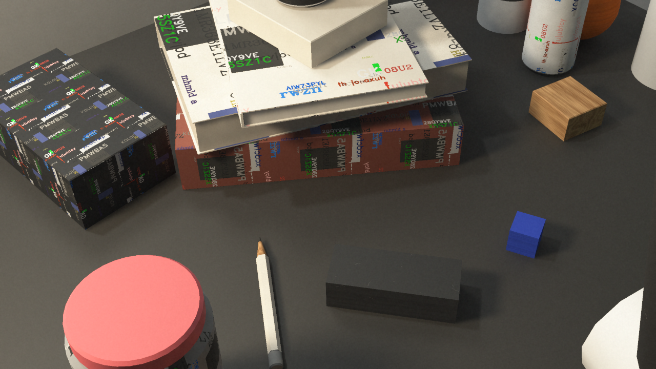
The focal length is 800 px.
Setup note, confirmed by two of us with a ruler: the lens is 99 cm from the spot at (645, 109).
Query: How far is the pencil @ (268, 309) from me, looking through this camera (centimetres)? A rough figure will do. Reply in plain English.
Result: Depth: 76 cm.
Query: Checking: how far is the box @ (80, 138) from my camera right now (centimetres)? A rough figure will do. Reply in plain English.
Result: 86 cm.
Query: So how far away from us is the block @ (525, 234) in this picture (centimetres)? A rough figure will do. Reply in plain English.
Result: That's 80 cm.
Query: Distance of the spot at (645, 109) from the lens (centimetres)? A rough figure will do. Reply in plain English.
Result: The answer is 99 cm.
